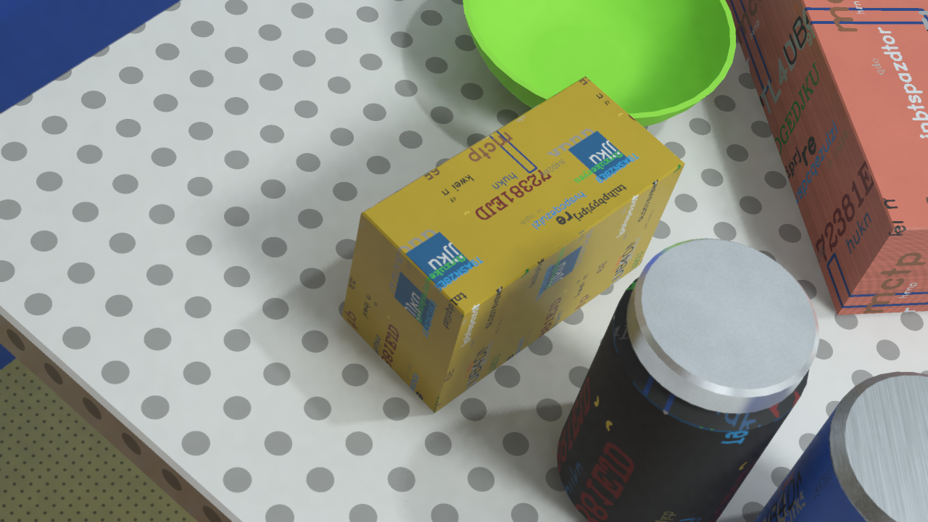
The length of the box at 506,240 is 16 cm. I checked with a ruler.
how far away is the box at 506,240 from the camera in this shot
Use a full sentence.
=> Seen from the camera, the box at 506,240 lies at a depth of 63 cm.
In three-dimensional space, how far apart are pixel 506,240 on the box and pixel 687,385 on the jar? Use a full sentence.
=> The vector from pixel 506,240 on the box to pixel 687,385 on the jar has a length of 11.8 cm.
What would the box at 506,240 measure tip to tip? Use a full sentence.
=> The longest visible dimension of the box at 506,240 is 16 cm.
